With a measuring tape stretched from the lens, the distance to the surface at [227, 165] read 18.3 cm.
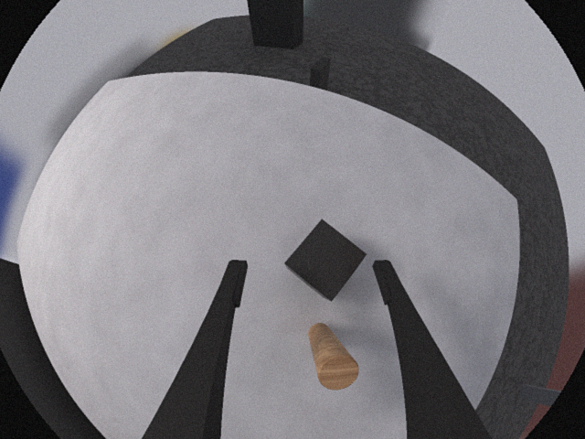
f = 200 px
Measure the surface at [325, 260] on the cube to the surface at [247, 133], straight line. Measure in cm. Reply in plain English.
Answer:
Straight-line distance, the surface at [325, 260] on the cube to the surface at [247, 133]: 15.8 cm.
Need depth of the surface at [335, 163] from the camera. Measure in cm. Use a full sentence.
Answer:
The camera is separated from the surface at [335, 163] by 18.1 cm.
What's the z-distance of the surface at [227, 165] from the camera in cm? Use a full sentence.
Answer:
Measured from the camera, the surface at [227, 165] is 18.3 cm away.
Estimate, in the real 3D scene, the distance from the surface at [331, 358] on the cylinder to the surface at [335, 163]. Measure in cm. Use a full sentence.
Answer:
The segment joining the surface at [331, 358] on the cylinder and the surface at [335, 163] has a length of 16.1 cm.
